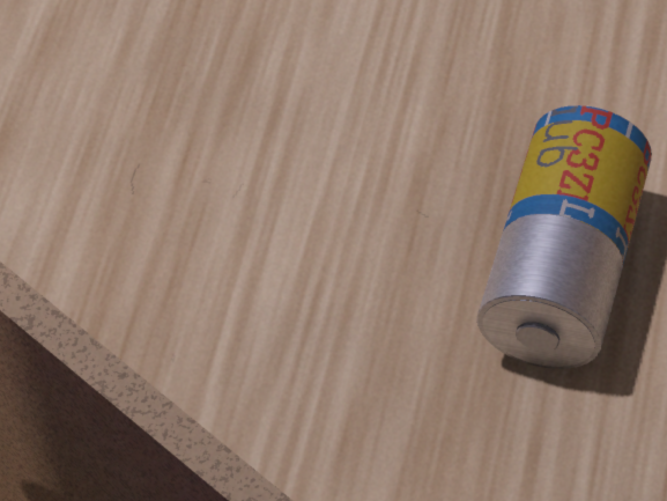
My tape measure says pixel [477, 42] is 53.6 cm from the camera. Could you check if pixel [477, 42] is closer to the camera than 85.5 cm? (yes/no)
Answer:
yes
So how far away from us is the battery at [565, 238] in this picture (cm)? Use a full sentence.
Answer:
Relative to the camera, the battery at [565, 238] sits at a depth of 46.2 cm.
